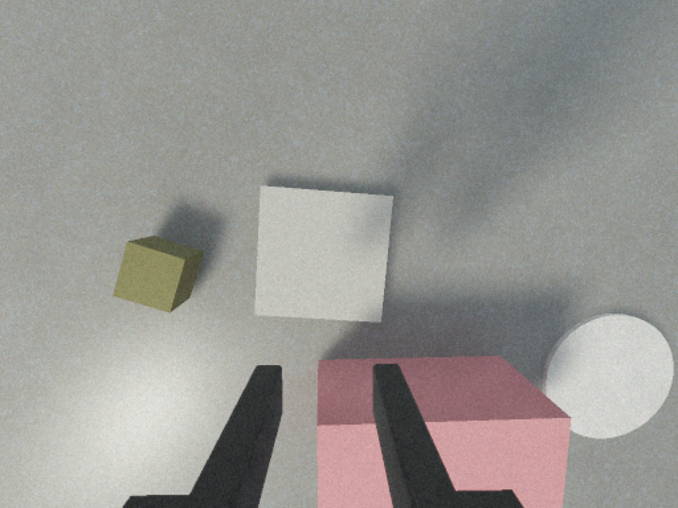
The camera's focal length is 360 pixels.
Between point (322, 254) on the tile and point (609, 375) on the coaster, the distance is 208 millimetres.
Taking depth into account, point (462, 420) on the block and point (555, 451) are 49 millimetres apart.
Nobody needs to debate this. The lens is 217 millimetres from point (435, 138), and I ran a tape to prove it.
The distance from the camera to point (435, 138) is 217 millimetres.
